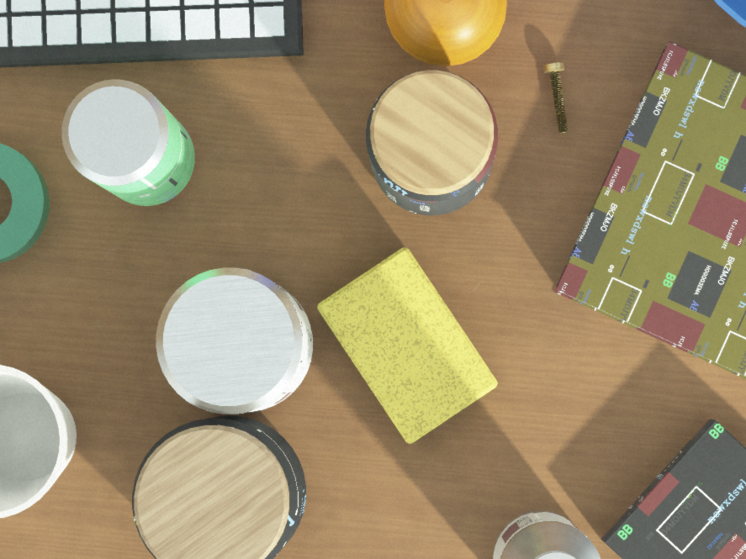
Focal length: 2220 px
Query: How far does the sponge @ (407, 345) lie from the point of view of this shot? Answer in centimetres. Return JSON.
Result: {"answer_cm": 119.6}
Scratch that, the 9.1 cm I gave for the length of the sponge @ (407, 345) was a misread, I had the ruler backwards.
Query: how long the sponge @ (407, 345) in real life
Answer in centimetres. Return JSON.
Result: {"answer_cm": 9}
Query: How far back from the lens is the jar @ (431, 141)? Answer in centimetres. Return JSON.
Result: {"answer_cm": 111.1}
